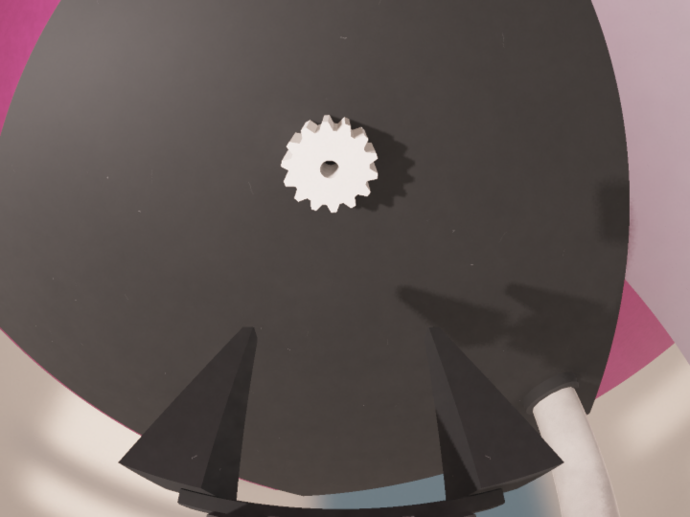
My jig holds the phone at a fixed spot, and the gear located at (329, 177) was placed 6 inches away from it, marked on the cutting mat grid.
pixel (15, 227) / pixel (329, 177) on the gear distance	13 inches.
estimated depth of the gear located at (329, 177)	6 inches.
